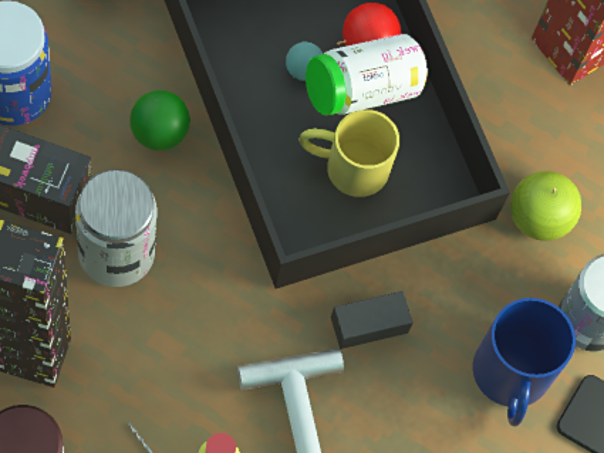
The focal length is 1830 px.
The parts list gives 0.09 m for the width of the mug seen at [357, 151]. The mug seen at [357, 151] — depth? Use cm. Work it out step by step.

Real size = 9.0 cm (from the question)
Endpoints: (328, 171), (390, 121)
Size in pixels = √((390 - 328)² + (171 - 121)²) = 80 px
Depth = focal length · real size / size in pixels = 1830 · 9.0 / 80 = 205.9 cm
